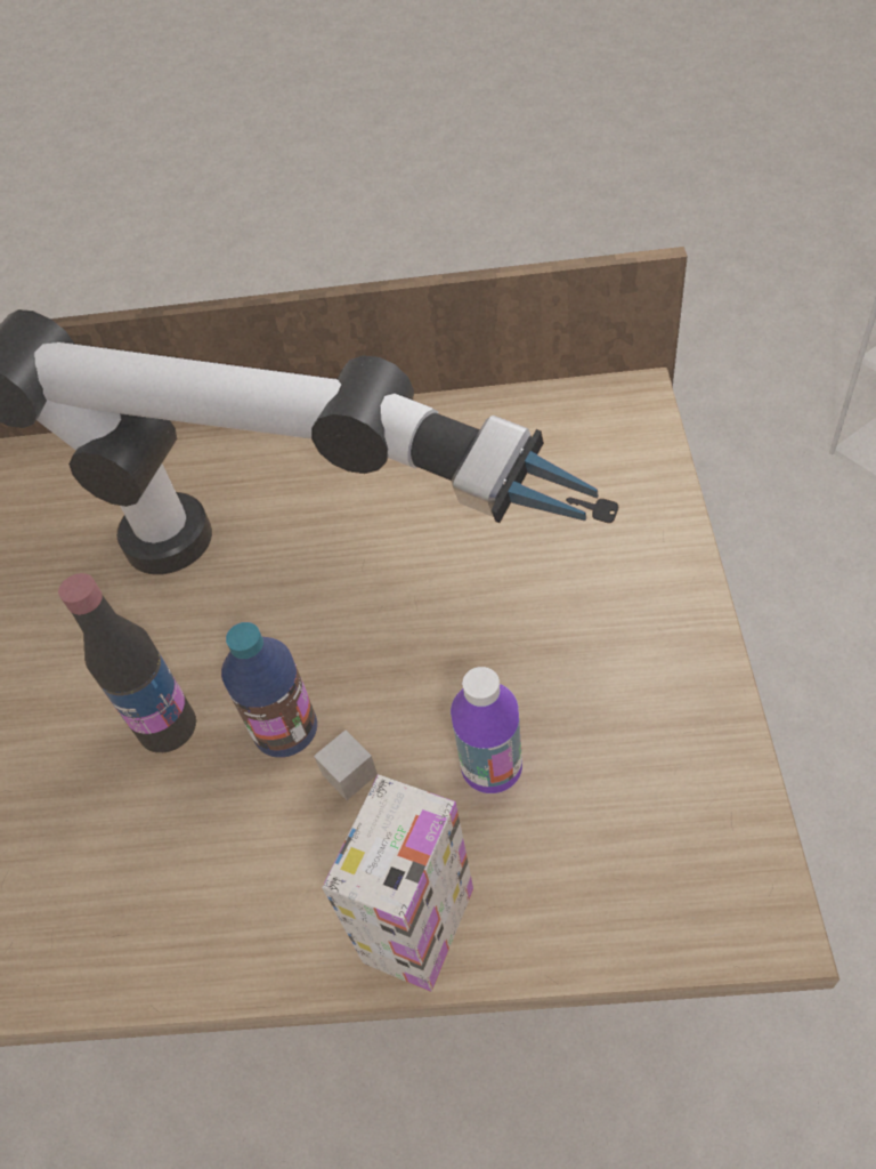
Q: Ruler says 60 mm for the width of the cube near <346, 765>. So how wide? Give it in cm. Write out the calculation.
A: Physical span = 6.0 cm (your figure)
No estimate is needed, so the answer is 6.0 cm.
